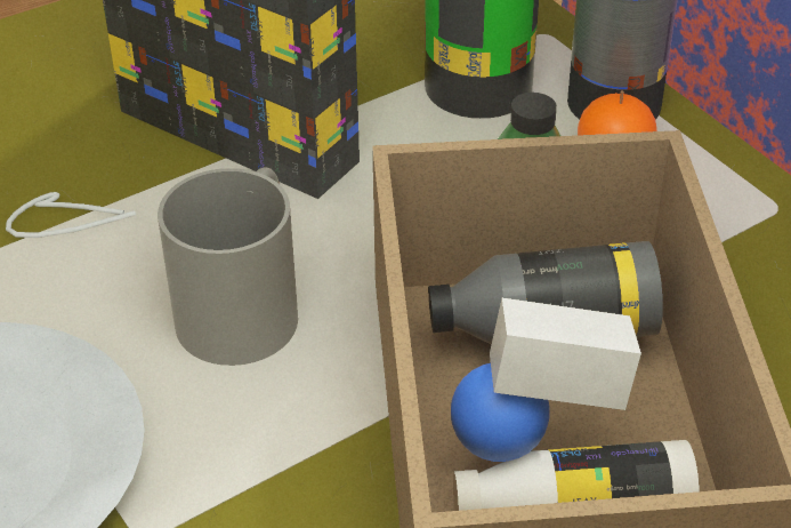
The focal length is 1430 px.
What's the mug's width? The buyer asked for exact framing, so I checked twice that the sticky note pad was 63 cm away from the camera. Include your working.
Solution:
Depth ≈ 89.7 cm
Edge pixels: (166, 273), (294, 260)
Size in pixels = √((294 − 166)² + (273 − 260)²) = 129 px
Real size = depth × size in pixels ÷ focal length = 89.7 × 129 ÷ 1430 = 8.1 cm
